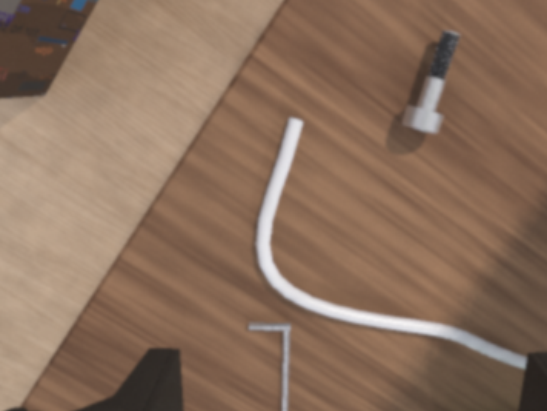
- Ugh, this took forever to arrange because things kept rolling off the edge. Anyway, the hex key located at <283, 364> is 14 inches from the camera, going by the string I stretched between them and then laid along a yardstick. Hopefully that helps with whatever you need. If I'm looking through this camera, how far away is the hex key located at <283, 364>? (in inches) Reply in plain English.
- According to the information above, 14 inches.
